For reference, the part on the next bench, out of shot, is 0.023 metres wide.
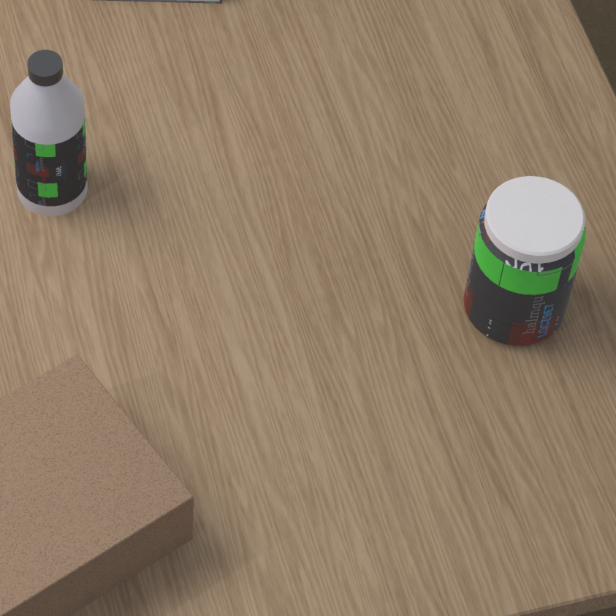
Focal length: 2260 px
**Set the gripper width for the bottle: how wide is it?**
0.06 metres

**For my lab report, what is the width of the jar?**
0.09 metres

